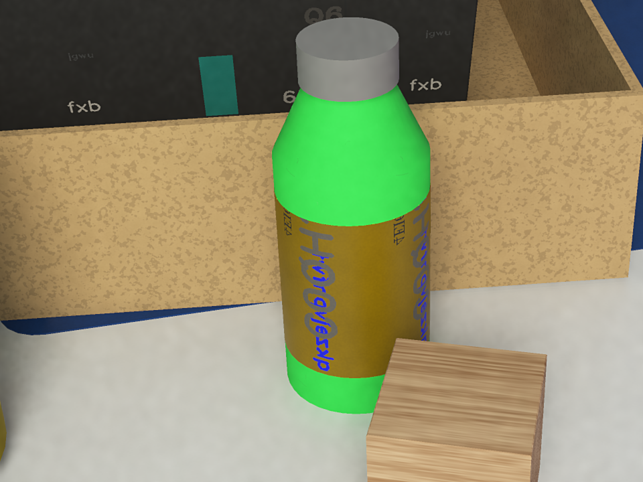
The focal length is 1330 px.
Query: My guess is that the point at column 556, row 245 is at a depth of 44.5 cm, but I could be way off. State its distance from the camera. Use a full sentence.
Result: The scene depth at the point at column 556, row 245 is 48 cm.
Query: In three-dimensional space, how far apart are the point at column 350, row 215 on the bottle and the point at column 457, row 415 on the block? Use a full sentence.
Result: The point at column 350, row 215 on the bottle and the point at column 457, row 415 on the block are 6.8 cm apart.
